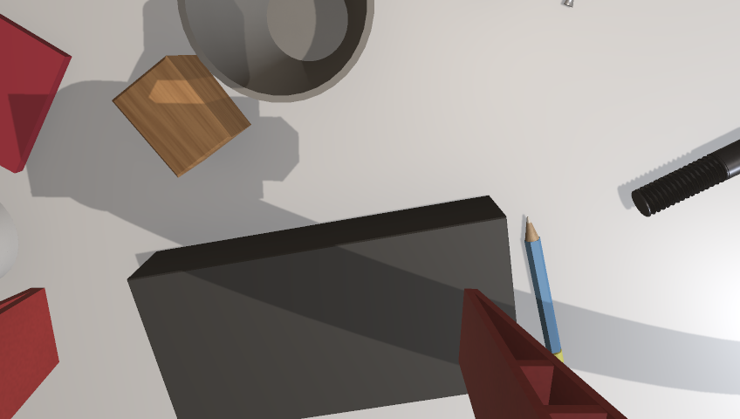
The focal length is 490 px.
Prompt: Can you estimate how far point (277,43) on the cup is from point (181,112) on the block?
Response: around 7.5 centimetres

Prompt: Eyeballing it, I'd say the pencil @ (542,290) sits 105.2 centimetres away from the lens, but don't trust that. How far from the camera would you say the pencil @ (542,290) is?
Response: around 34.5 centimetres

